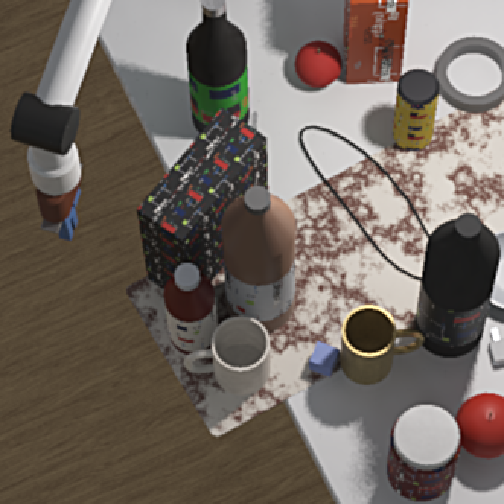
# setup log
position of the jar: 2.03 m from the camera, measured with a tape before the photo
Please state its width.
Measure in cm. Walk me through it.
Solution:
Distance = 203.0 cm (as stated)
Endpoints: (390, 446), (457, 460)
Size in pixels = sqrt((457 - 390)^2 + (460 - 446)^2) = 68 px
Focal length ≈ 2140 px
Real size = distance * size in pixels / focal length = 203.0 * 68 / 2140 = 6.5 cm
